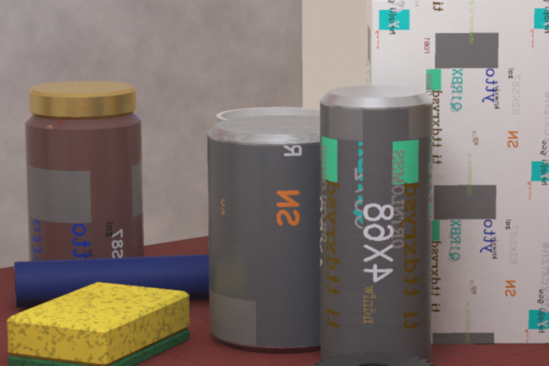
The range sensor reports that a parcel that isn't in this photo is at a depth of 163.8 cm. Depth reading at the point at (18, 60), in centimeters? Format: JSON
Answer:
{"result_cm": 152.7}
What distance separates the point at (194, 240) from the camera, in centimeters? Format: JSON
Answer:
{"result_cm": 127.5}
